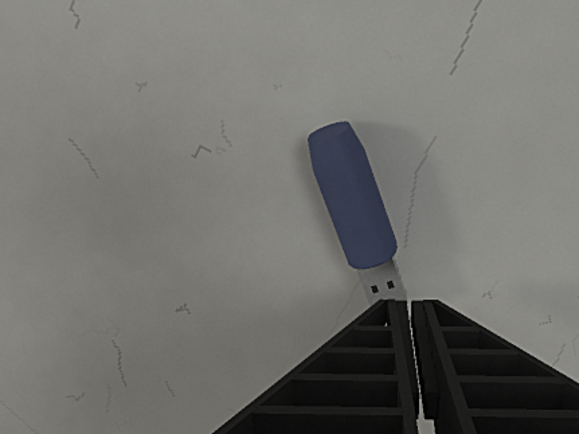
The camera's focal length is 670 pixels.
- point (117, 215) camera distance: 15.2 centimetres
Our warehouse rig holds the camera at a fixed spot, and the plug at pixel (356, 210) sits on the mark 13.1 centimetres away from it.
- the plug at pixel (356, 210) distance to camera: 13.1 centimetres
